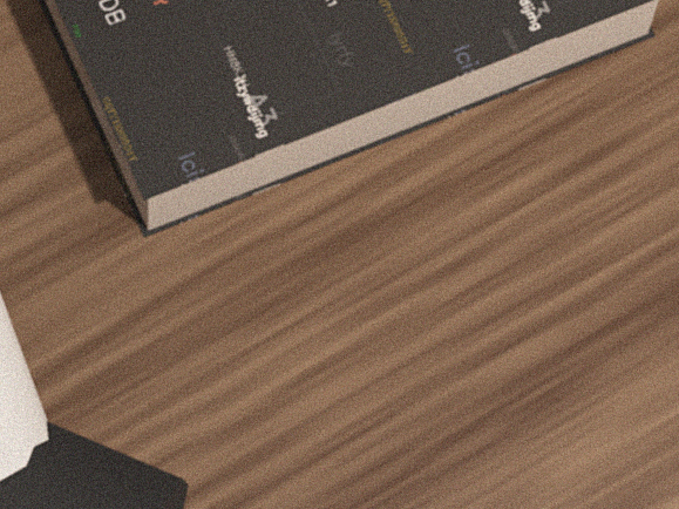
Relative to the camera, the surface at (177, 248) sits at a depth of 109.2 cm.
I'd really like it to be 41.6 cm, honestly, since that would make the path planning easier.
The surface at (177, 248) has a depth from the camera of 109.2 cm.
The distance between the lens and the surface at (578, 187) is 110.6 cm.
